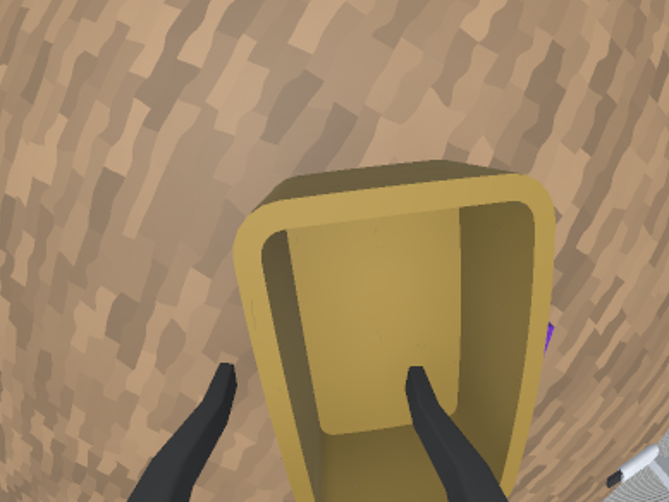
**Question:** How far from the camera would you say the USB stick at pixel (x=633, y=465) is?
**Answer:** 187 millimetres.

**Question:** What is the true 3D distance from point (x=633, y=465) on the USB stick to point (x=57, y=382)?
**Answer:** 379 millimetres.

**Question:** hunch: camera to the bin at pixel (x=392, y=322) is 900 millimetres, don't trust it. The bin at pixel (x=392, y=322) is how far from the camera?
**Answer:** 144 millimetres.

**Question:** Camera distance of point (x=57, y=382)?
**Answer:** 154 millimetres.

